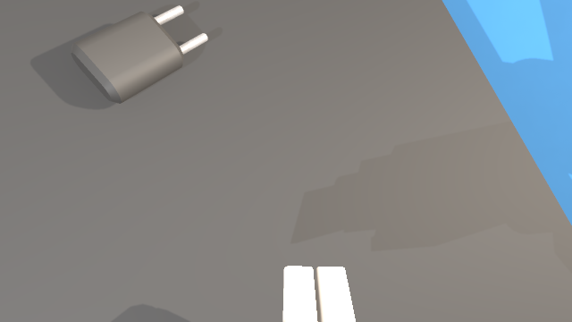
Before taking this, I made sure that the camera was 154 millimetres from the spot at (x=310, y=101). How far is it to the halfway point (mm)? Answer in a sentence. That would be 77 millimetres.
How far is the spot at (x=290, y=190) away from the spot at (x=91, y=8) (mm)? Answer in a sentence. I get 100 millimetres.
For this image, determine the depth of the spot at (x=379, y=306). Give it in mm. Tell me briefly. Depth: 137 millimetres.
